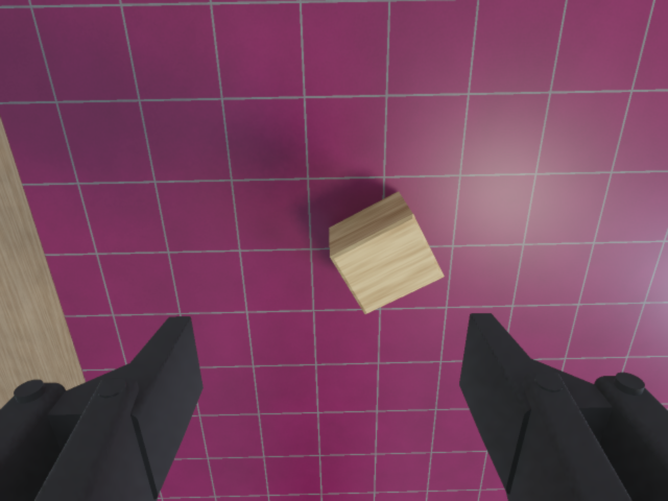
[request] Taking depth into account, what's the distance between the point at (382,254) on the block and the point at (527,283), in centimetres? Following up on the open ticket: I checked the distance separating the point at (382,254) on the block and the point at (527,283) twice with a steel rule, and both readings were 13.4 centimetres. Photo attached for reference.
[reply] 13.4 cm
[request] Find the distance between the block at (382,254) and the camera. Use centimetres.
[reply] 22.7 cm
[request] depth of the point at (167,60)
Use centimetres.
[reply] 23.4 cm
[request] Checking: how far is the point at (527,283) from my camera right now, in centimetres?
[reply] 29.5 cm
